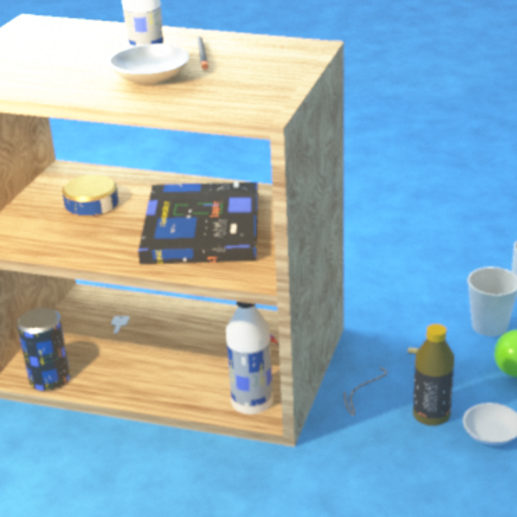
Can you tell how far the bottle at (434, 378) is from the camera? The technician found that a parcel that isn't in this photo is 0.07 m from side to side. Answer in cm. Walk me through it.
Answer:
Real span ≈ 5.7 cm
Opposite edges: (414, 374), (451, 375)
Span in pixels = sqrt((451 - 414)^2 + (375 - 374)^2) = 37 px
Focal length ≈ 1040 px
Depth = focal length * real span / span in pixels = 1040 * 5.7 / 37 = 160.2 cm
